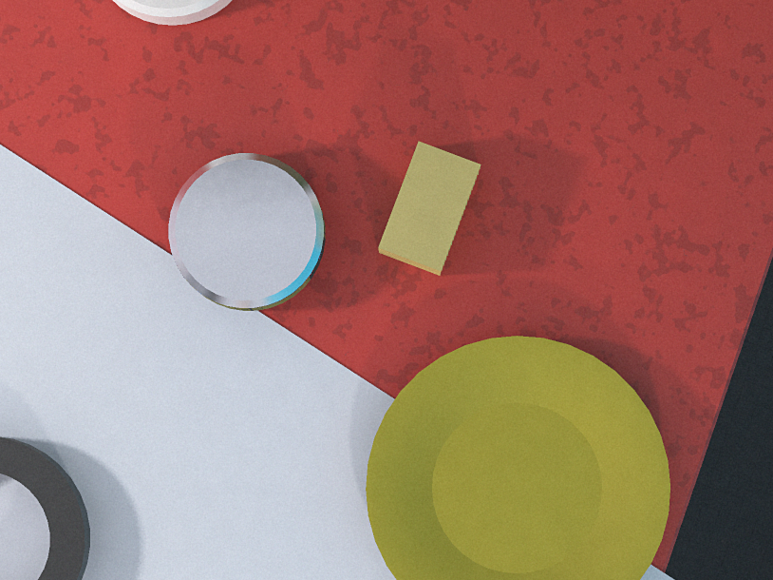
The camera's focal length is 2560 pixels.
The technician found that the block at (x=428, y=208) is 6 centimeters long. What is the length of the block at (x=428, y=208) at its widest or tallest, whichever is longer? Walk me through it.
Real size = 6.0 cm (as stated)
Answer: 6.0 cm
